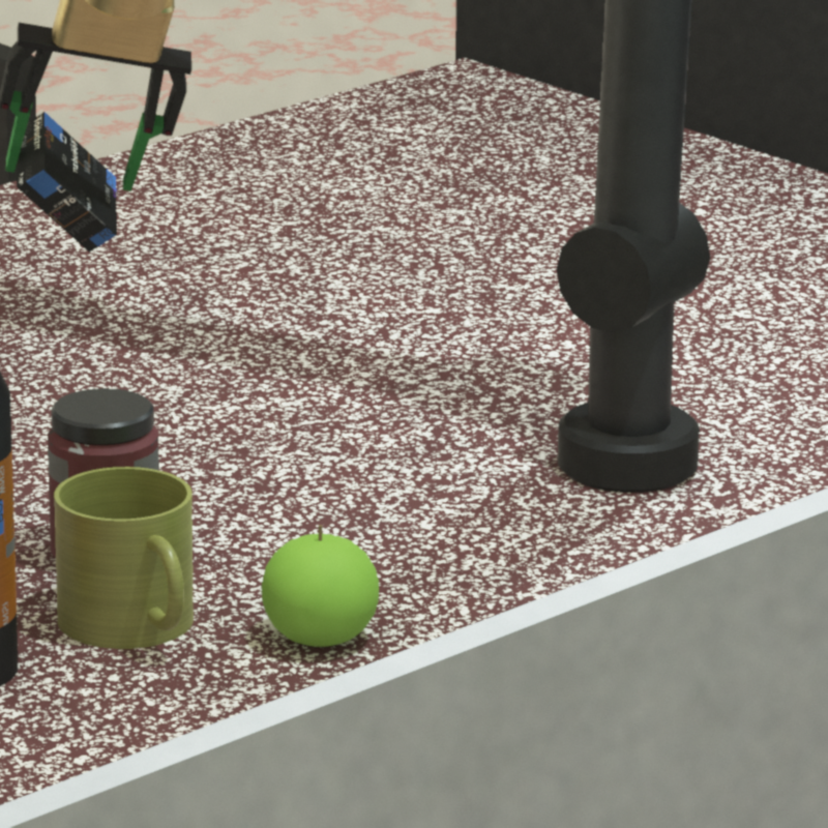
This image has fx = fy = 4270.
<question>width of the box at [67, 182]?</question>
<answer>0.1 metres</answer>
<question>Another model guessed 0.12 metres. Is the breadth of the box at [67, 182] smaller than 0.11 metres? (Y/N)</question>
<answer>Y</answer>
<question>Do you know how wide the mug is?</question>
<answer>0.09 metres</answer>
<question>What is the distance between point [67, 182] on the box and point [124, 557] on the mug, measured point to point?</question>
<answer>0.55 metres</answer>
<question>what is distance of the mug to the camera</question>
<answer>2.69 metres</answer>
